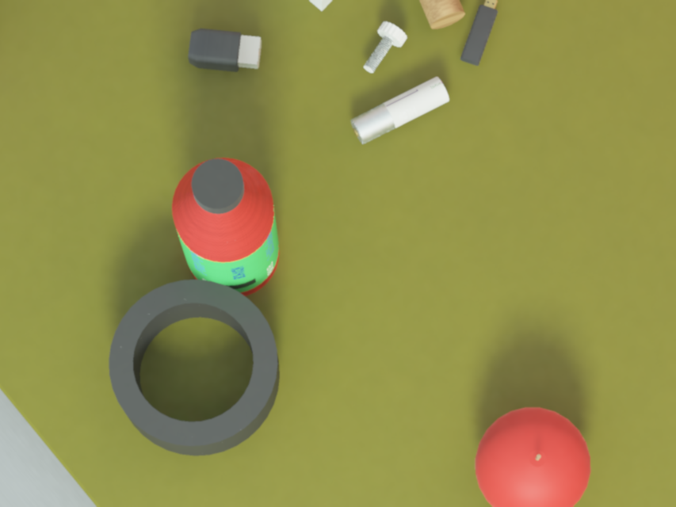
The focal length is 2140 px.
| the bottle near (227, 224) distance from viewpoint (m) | 1.3 |
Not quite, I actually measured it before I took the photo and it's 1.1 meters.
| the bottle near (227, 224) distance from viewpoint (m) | 1.1 |
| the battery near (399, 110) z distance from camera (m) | 1.2 |
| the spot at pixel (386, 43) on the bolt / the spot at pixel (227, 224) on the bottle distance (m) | 0.2 |
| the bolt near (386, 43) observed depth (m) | 1.2 |
